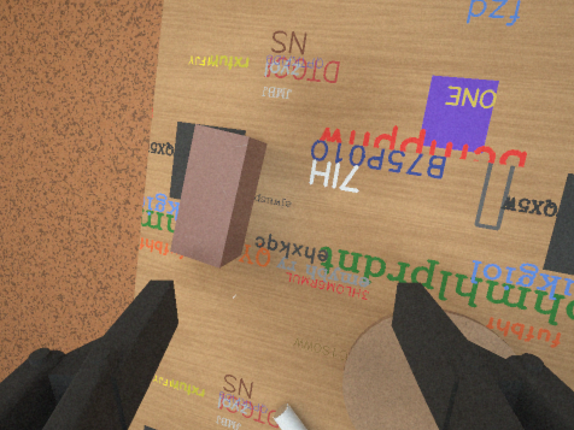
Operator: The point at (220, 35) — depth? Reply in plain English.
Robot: Maybe 17.3 cm.
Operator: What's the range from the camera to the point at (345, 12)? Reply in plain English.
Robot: About 15.8 cm from the camera.
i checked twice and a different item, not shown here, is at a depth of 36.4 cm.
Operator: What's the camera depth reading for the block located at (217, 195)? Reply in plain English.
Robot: Its depth is about 15.3 cm.
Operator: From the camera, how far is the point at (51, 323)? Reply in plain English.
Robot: The point at (51, 323) sits about 107.4 cm away.
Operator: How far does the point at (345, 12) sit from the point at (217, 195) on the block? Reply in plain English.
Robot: Close to 10.7 cm.
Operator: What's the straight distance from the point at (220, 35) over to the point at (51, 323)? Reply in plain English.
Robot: It's about 124.7 cm.
